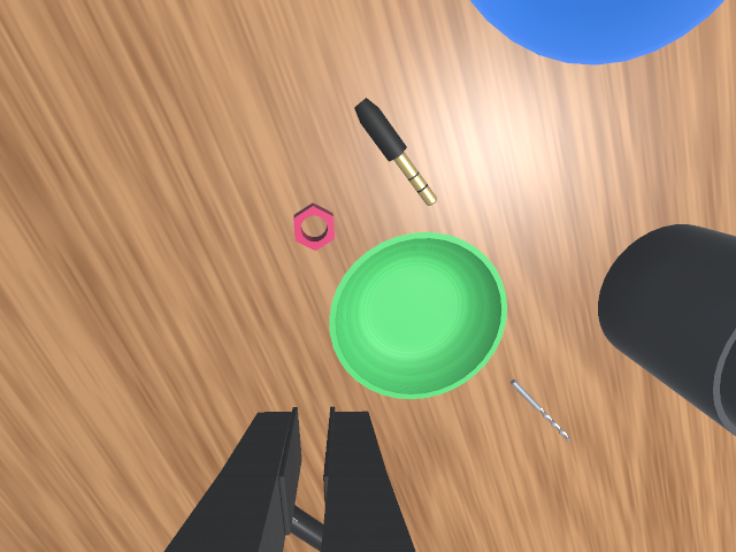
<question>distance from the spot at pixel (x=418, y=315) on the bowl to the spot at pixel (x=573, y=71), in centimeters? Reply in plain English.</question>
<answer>Estimated: 14.3 cm.</answer>
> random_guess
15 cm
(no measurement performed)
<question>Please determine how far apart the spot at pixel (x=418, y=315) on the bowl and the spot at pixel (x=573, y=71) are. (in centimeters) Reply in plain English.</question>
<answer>Just about 14.3 cm.</answer>
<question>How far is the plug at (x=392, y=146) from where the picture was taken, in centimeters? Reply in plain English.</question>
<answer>It's 21.4 cm away.</answer>
